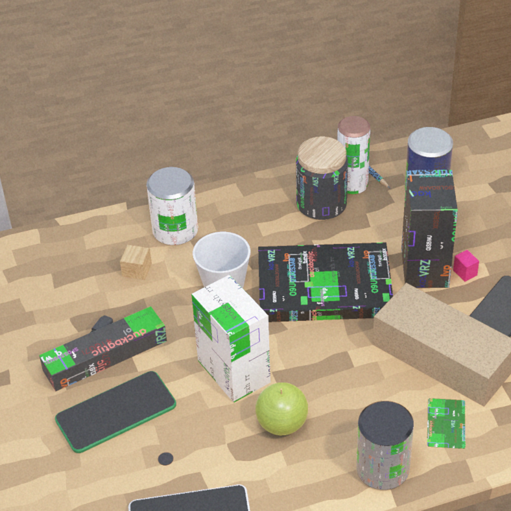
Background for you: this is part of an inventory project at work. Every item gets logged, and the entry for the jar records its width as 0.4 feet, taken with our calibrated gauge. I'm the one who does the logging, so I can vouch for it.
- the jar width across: 0.4 feet
